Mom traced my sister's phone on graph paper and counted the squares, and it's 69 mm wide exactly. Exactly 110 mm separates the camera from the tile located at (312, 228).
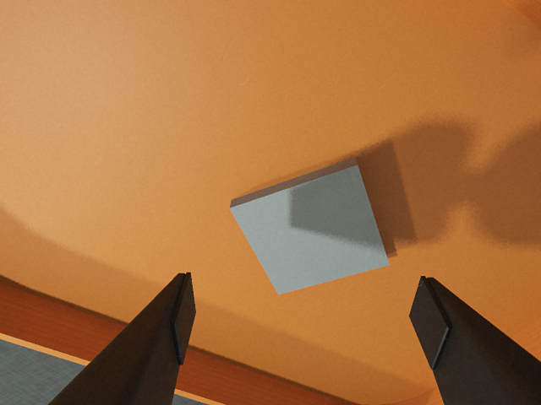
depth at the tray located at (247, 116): 97 mm
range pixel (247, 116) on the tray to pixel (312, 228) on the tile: 39 mm
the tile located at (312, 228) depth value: 110 mm
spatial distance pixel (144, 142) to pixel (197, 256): 44 mm
